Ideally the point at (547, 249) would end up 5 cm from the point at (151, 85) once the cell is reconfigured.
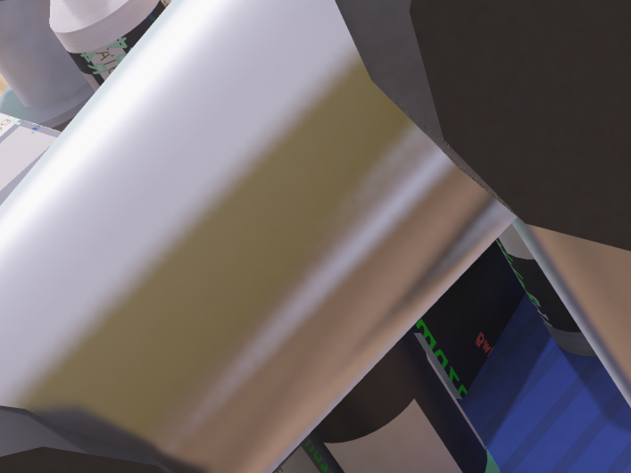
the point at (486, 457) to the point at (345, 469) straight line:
6 cm
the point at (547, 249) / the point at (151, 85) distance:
9 cm
